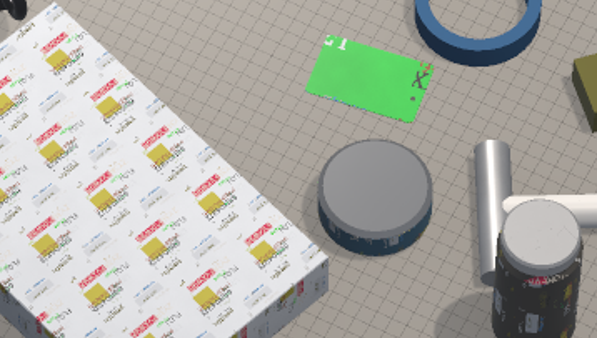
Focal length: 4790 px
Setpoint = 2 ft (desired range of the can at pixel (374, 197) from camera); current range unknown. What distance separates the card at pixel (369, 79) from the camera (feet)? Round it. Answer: 12 ft
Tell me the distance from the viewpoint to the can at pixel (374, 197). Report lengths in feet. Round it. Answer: 12 ft
